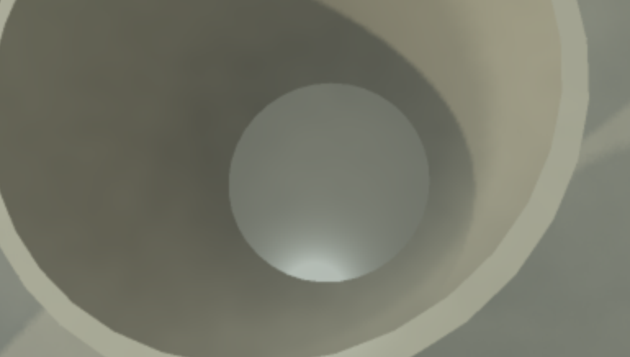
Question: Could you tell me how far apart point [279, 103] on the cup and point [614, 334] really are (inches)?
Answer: 4

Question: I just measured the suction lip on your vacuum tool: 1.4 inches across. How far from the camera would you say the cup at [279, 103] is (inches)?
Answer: 5

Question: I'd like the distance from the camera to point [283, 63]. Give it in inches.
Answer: 5

